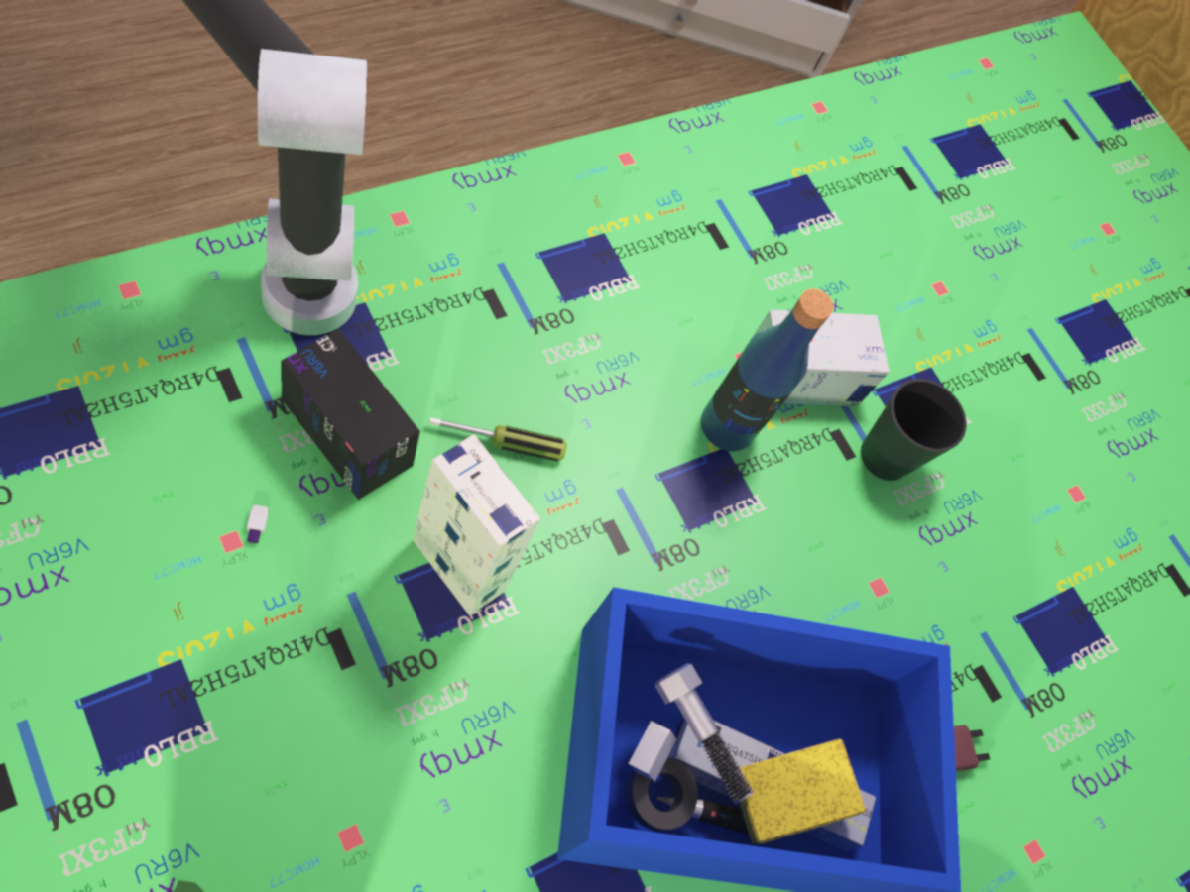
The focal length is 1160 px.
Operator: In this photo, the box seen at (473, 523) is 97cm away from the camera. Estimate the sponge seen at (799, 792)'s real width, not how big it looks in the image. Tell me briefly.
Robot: Measured across, the sponge seen at (799, 792) comes to 6cm.
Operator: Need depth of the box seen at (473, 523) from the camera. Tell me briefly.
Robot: In camera coordinates, the box seen at (473, 523) has a depth of 97cm.
